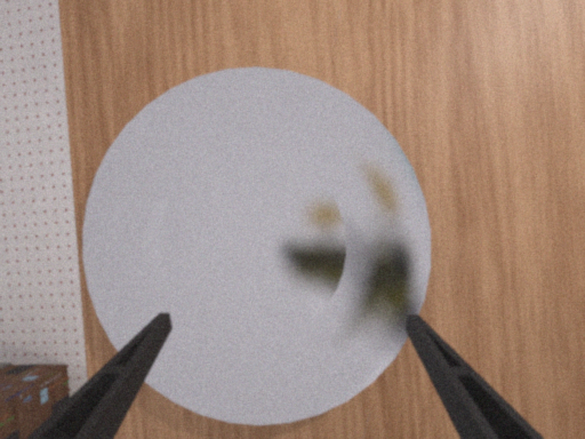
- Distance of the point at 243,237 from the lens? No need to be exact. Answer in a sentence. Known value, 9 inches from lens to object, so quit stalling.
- The depth at the point at 243,237 is 9 inches.
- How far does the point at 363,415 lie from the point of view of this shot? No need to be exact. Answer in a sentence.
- The camera sees the point at 363,415 at a depth of 9 inches.
